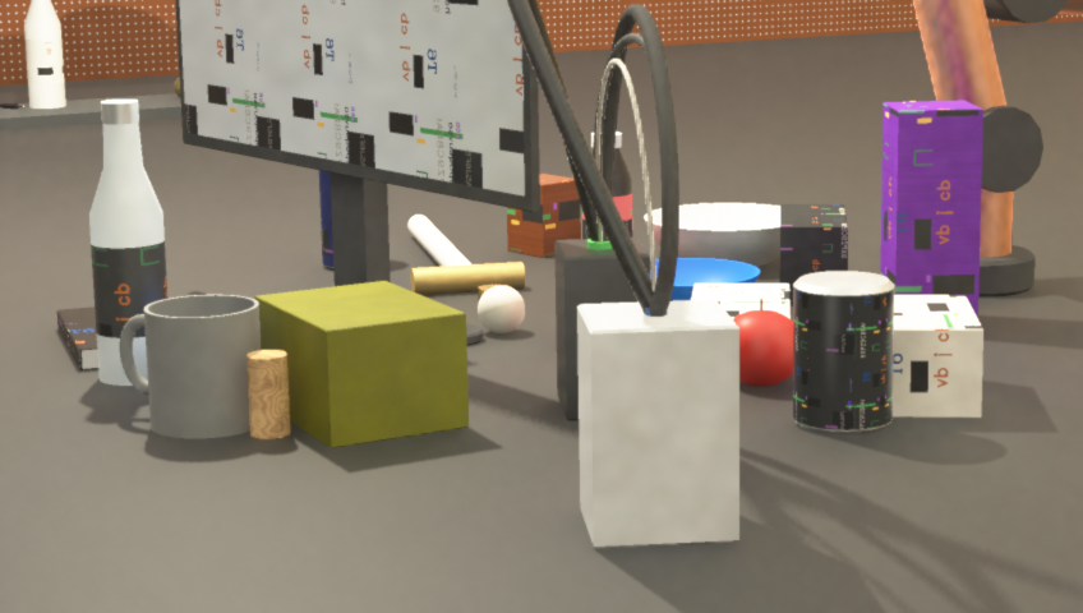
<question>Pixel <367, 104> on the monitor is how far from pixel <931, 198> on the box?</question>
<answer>Roughly 0.5 metres.</answer>
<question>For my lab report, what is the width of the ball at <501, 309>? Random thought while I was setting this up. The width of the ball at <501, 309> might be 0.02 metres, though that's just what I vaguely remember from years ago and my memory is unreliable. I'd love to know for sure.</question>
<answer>Probably around 0.04 metres.</answer>
